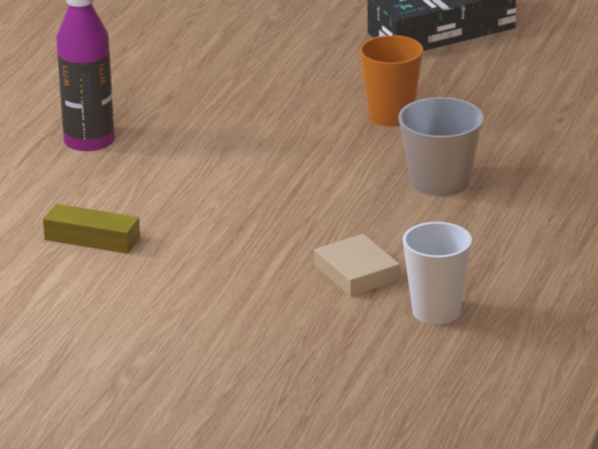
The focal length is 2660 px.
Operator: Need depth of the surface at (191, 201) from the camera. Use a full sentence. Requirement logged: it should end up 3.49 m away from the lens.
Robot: The surface at (191, 201) is at a depth of 2.88 m.
